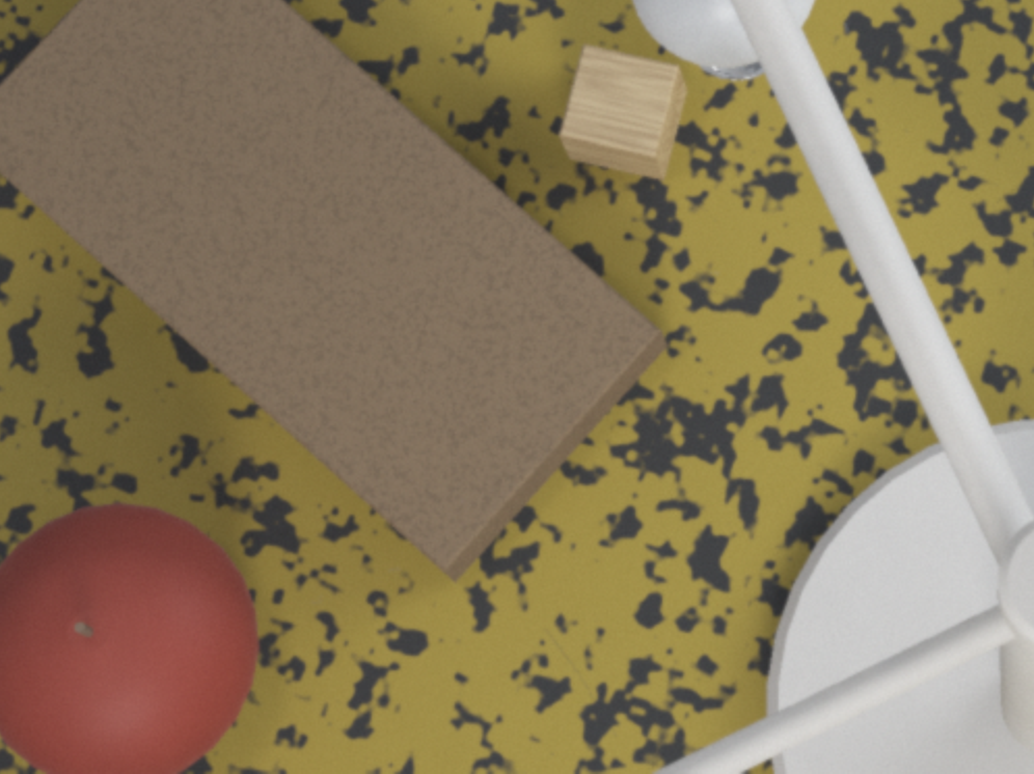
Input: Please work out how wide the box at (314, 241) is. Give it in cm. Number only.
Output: 8.1
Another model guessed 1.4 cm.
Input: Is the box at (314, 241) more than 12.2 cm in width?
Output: nope
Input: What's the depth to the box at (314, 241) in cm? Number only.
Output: 109.8
